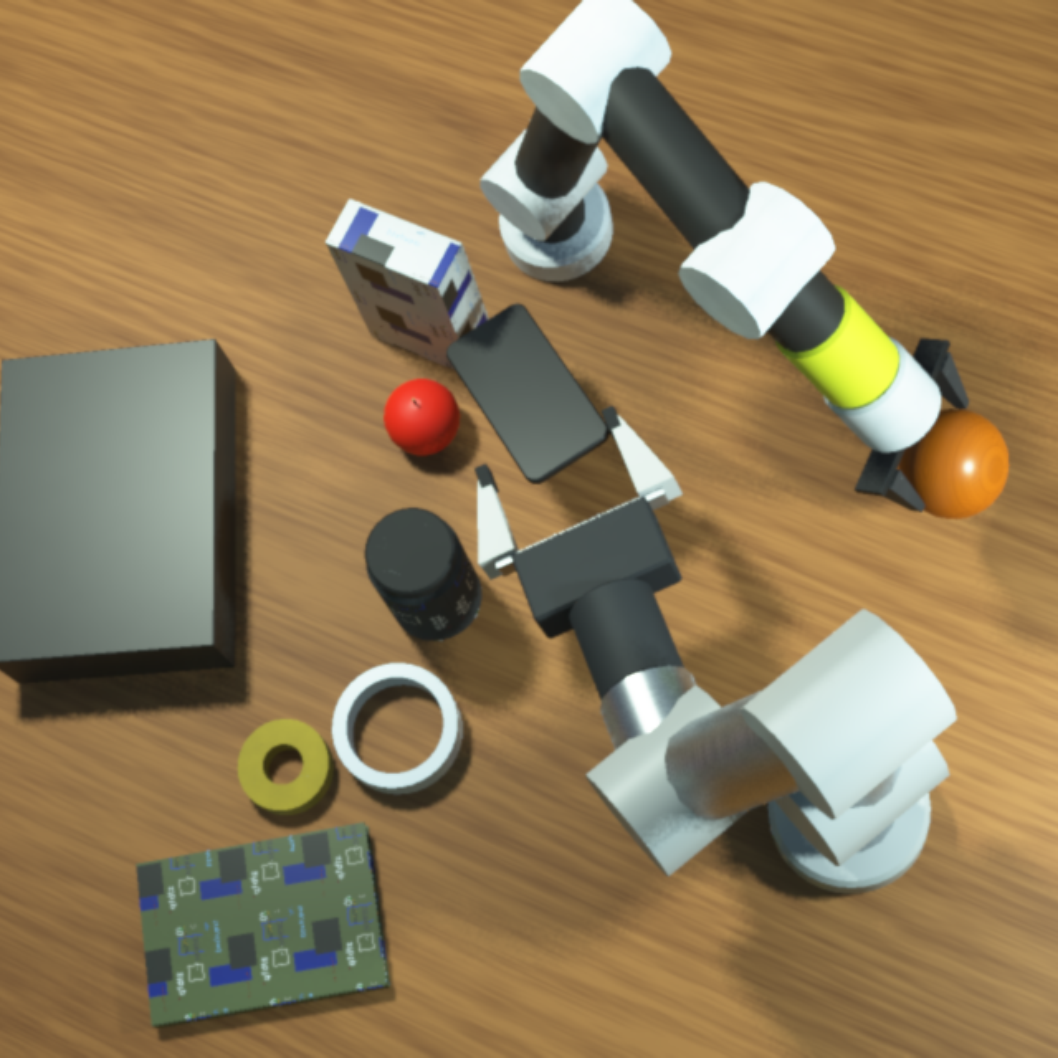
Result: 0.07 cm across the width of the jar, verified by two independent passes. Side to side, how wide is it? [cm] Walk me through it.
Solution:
0.07 cm can't be right, so I'll go by the picture.
Distance from the camera ≈ 159.3 cm
Edges: (384, 600), (463, 547)
Apparent span = √((463 − 384)² + (600 − 547)²) = 95 px
Focal length ≈ 2170 px
Physical span = distance from the camera × apparent span ÷ focal length = 159.3 × 95 ÷ 2170 = 7.0 cm
